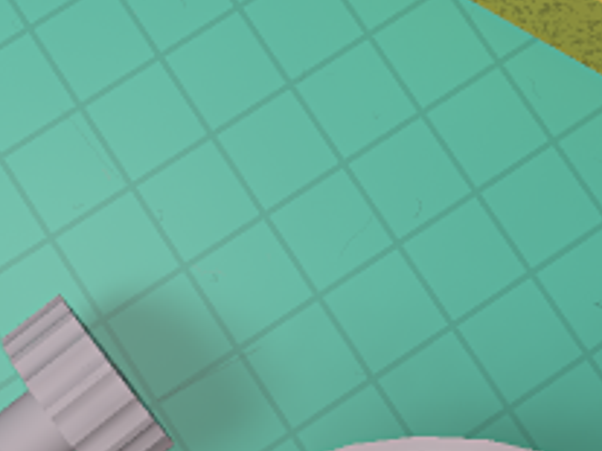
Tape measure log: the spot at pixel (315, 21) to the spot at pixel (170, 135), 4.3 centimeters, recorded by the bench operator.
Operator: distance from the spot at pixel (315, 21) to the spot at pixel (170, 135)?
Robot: 4.3 centimeters
